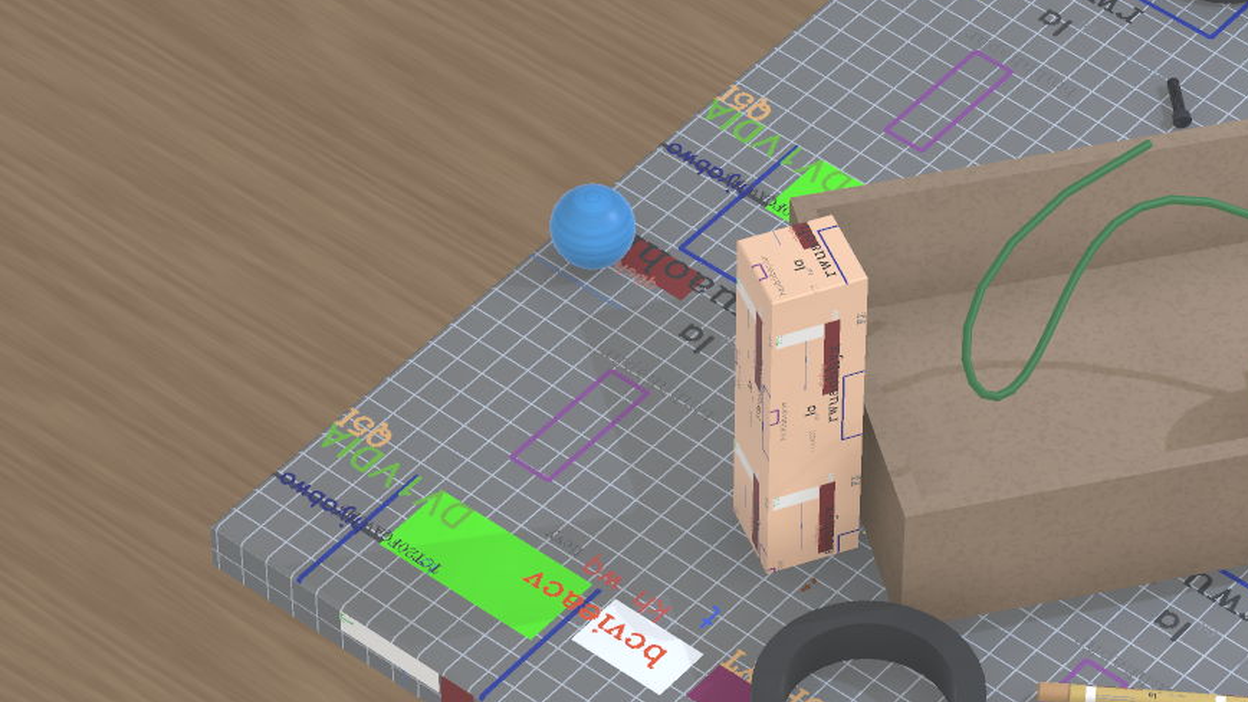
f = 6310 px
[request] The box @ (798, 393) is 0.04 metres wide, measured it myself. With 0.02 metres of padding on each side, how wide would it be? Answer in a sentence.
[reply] It works out to 0.08 metres.
